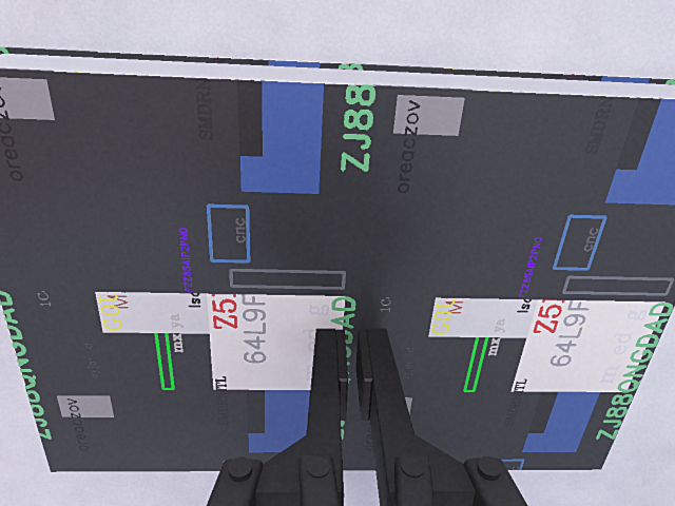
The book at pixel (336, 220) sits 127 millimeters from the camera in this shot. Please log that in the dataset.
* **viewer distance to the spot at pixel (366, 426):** 162 millimeters
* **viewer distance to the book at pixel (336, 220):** 127 millimeters
